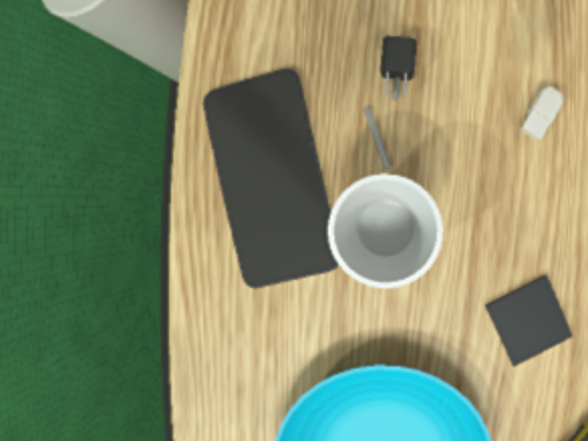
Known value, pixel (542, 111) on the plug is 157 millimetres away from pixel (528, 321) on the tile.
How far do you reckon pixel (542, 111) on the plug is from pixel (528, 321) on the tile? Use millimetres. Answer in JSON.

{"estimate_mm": 157}

